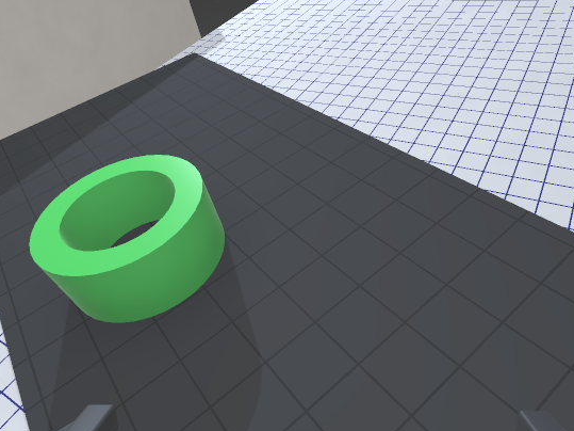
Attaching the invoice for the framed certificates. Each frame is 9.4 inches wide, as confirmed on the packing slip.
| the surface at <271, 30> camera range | 23.6 inches |
